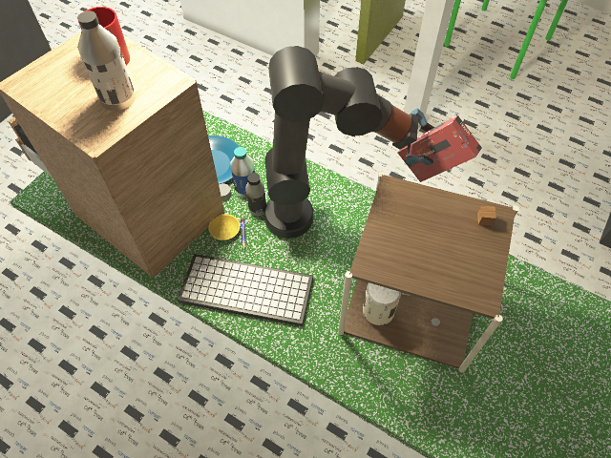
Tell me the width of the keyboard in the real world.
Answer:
12.6cm
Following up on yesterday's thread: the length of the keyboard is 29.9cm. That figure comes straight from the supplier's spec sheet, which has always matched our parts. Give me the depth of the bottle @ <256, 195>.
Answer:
135.7cm
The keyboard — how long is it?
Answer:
29.9cm
